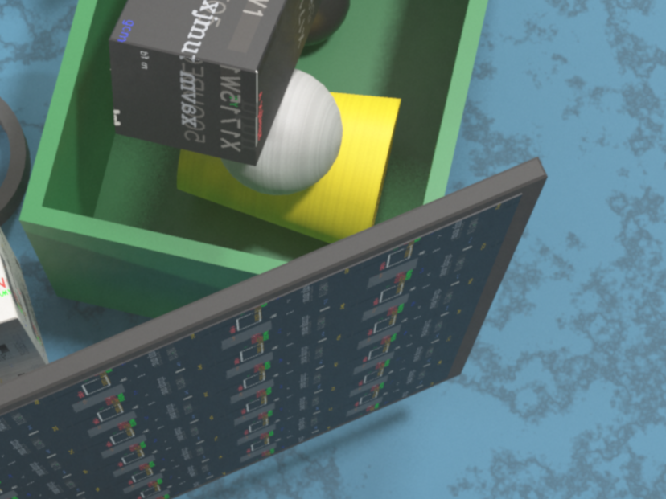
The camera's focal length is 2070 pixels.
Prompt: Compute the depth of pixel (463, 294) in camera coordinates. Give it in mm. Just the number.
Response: 860

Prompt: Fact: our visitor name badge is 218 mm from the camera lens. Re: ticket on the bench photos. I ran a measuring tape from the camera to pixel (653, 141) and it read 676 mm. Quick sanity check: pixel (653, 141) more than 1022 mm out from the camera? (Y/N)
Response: N

